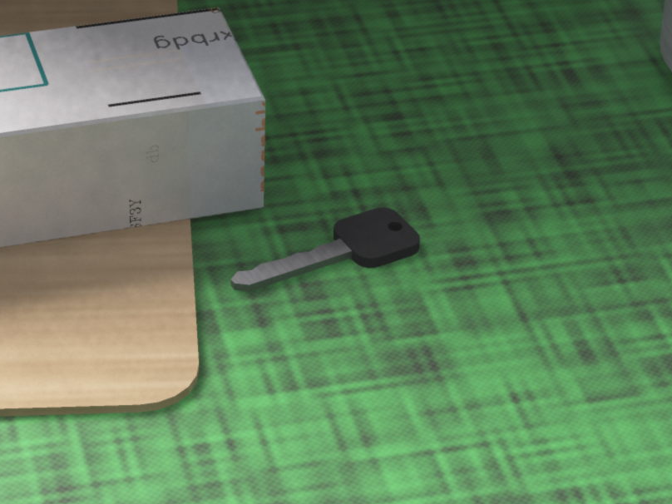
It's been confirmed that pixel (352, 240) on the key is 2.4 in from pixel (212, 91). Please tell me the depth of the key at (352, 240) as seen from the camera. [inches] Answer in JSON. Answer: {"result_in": 29.1}
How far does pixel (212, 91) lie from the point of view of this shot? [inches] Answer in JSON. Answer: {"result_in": 28.7}
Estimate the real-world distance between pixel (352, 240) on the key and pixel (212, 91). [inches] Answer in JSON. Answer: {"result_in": 2.4}
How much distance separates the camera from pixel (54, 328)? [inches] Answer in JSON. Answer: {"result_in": 27.7}
